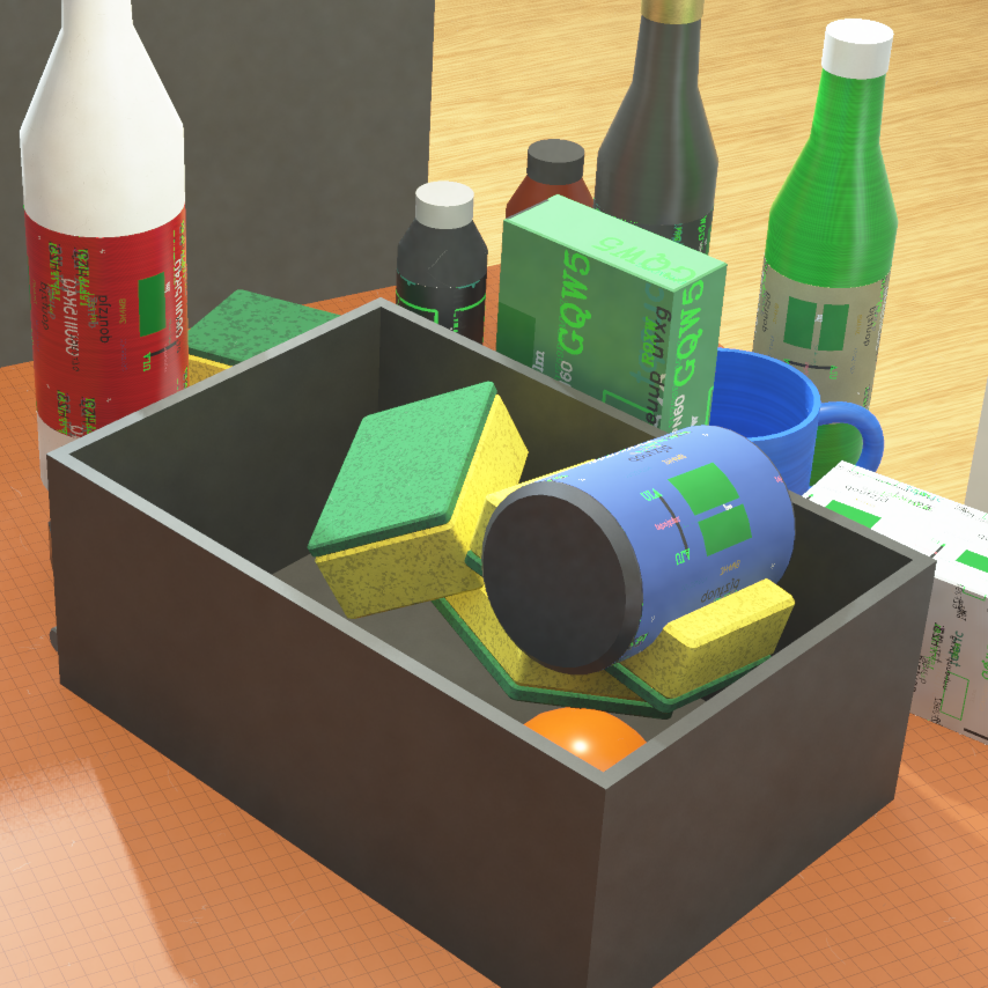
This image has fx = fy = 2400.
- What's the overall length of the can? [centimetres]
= 12.6
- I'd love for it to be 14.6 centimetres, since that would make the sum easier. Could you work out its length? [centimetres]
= 12.6
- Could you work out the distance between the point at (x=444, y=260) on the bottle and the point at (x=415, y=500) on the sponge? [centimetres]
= 30.4
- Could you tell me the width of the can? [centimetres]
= 6.7
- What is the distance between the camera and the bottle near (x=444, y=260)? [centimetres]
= 123.9
